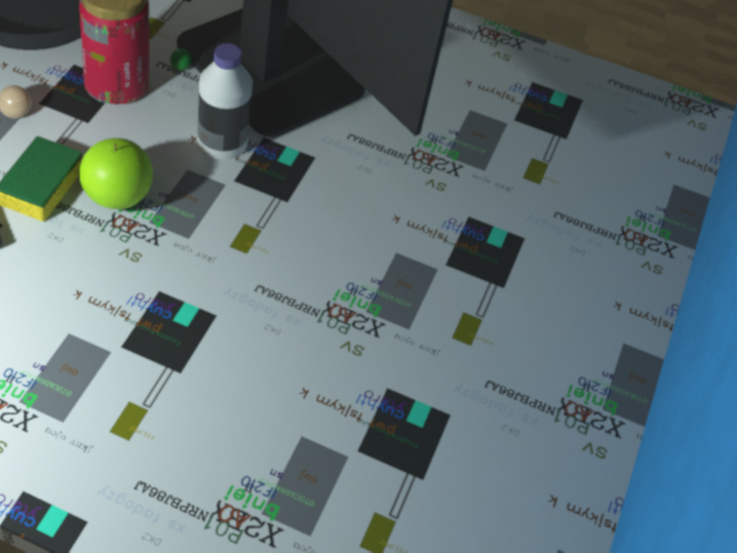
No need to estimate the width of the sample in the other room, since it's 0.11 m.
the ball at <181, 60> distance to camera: 1.48 m
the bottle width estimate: 0.06 m
